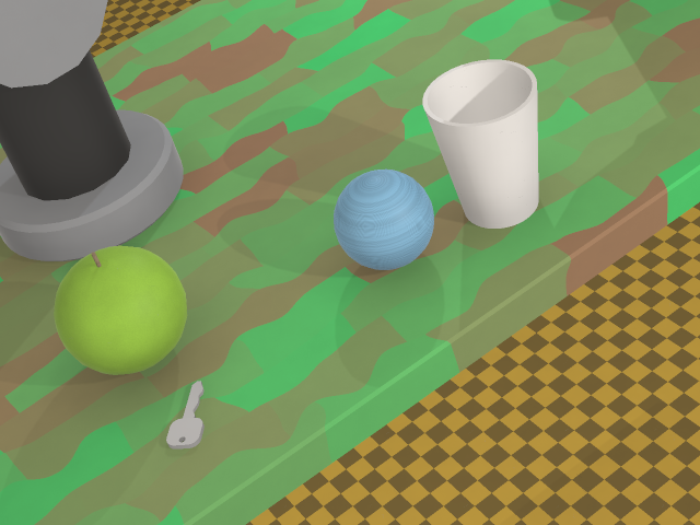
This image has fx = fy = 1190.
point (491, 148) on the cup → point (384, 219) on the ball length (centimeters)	7.8
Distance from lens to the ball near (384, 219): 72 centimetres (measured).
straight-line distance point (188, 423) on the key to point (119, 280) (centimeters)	9.3
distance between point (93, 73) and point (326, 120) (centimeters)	18.1
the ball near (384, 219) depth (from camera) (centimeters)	72
